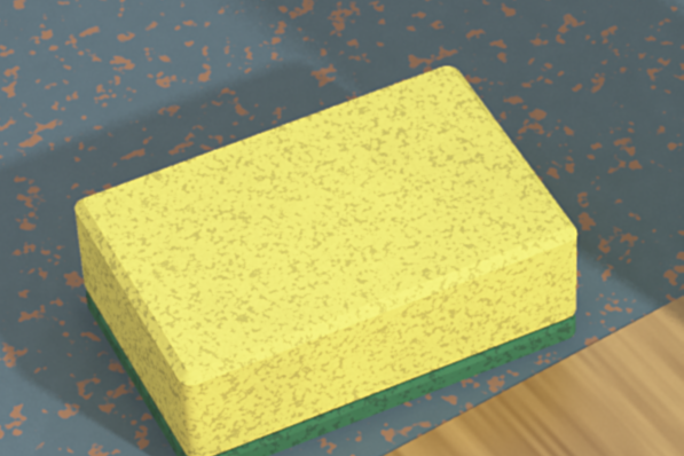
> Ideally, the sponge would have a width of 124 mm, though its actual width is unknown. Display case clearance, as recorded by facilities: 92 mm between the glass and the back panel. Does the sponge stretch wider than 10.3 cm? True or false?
False
